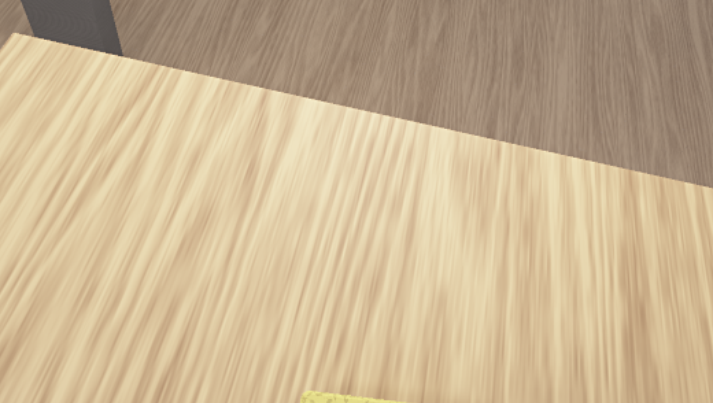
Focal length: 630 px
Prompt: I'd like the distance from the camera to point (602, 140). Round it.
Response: Approximately 60in

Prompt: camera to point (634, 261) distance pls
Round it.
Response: Approximately 13in

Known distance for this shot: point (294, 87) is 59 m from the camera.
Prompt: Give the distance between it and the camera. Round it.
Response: 59 m can't be right. It looks like about 59in.

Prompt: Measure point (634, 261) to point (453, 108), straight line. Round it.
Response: Approximately 48in

